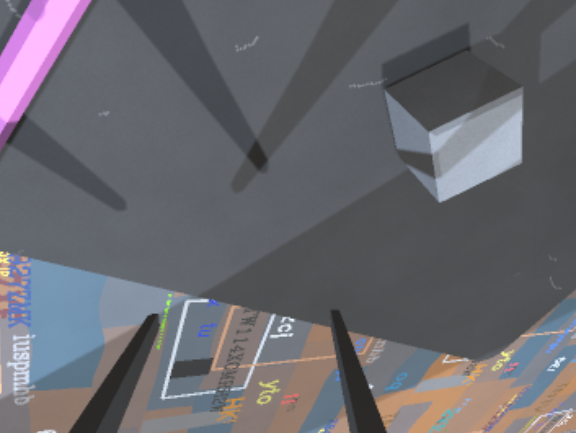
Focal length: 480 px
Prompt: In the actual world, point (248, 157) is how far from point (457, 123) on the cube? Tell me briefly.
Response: About 0.06 meters, straight-line.

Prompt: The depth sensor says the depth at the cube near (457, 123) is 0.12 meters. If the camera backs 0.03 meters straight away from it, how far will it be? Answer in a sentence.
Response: It works out to 0.15 meters.

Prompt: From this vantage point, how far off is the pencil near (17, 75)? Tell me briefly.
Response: 0.097 meters from the camera.

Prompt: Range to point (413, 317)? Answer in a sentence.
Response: The depth is 0.228 meters.

